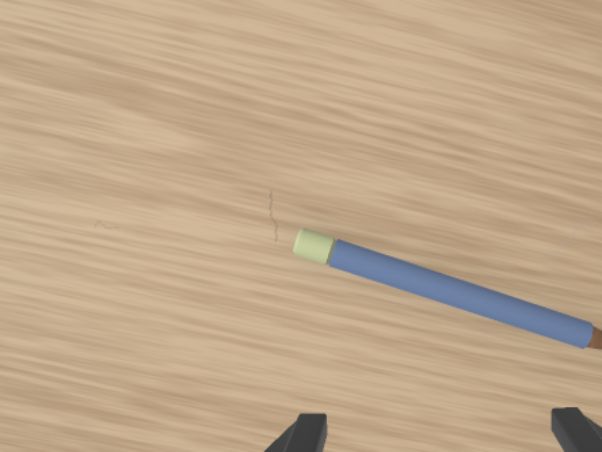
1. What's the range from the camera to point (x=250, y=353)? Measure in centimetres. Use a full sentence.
The range from the camera to point (x=250, y=353) is 19.6 centimetres.
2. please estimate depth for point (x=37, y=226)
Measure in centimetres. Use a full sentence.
The range from the camera to point (x=37, y=226) is 20.2 centimetres.
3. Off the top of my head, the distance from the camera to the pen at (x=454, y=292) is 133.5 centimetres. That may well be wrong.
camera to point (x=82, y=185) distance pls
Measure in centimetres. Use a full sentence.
The camera depth at point (x=82, y=185) is 20 centimetres.
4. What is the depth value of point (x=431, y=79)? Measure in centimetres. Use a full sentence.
Measured from the camera, point (x=431, y=79) is 18.4 centimetres away.
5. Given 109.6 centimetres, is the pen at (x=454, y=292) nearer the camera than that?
Yes.
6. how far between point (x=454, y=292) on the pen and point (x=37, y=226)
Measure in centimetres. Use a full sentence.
Point (x=454, y=292) on the pen and point (x=37, y=226) are 13.2 centimetres apart.
